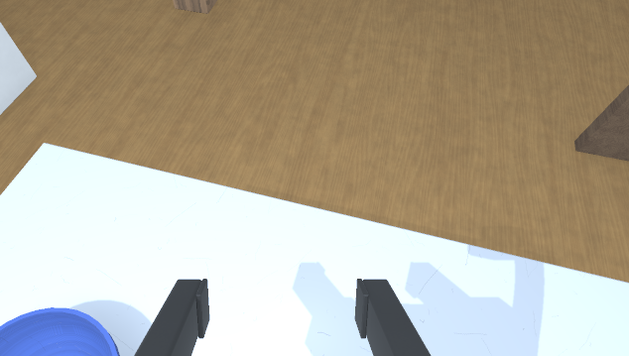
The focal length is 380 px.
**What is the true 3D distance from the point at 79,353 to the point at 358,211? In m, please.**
1.111 meters

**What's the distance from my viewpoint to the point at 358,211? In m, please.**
1.317 meters

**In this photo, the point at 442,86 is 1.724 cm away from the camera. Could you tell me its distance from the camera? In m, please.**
About 1.724 meters, going by the photo. Is 1.724 cm a typo?

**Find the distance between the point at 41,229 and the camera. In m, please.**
0.314 meters

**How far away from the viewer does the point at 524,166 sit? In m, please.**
1.485 meters

